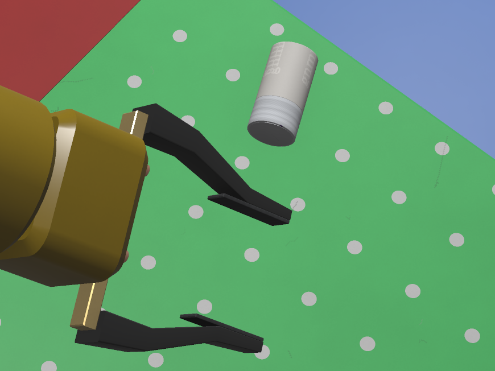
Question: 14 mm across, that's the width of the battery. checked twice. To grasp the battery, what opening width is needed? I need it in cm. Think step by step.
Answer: Actual size = 1.4 cm (from the question)
Answer: 1.4 cm
